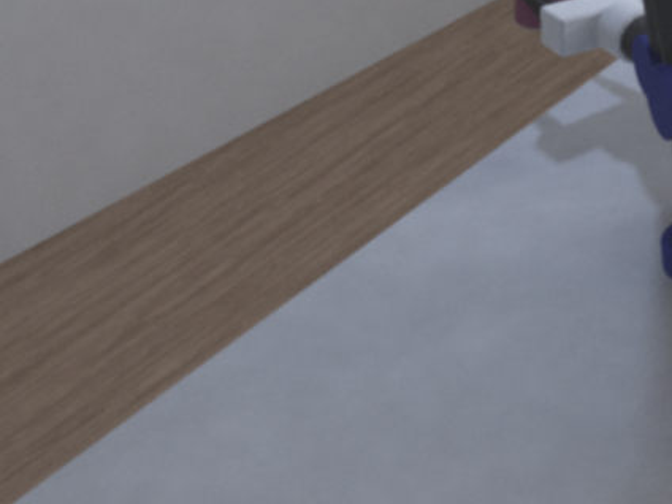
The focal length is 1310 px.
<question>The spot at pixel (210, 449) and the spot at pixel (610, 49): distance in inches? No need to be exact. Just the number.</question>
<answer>26</answer>
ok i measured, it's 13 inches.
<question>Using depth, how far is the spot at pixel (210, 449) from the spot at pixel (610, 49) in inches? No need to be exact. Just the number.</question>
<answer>13</answer>
